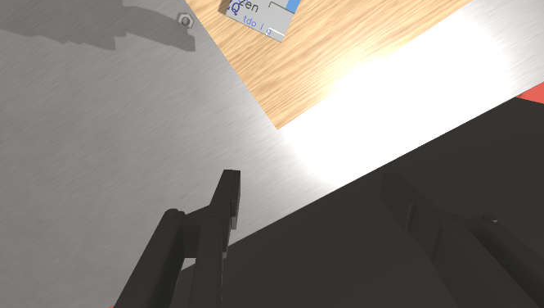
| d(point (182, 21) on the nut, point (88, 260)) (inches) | 16 |
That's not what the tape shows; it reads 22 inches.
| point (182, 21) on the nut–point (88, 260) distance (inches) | 22 |
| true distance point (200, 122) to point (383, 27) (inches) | 15 |
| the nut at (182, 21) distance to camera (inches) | 20 |
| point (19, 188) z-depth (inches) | 24 |
